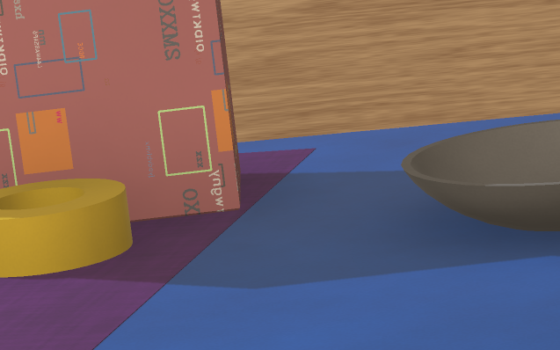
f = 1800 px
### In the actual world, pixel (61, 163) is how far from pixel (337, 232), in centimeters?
10.7 cm

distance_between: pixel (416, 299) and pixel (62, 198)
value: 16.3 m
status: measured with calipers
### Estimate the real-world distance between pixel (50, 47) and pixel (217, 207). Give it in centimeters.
8.1 cm

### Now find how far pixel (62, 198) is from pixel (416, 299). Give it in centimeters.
It looks closer to 16.3 cm, so I'd double-check that 16.3 m.

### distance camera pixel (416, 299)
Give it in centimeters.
49.5 cm

